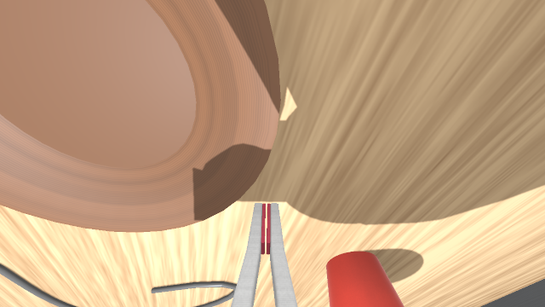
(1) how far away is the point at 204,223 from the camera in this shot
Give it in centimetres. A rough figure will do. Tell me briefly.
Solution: The camera sees the point at 204,223 at a depth of 15cm.
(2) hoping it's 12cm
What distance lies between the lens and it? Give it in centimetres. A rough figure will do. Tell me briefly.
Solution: Relative to the camera, the point at 204,223 sits at a depth of 15cm.
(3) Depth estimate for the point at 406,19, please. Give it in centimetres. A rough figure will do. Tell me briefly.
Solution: The range from the camera to the point at 406,19 is 8cm.
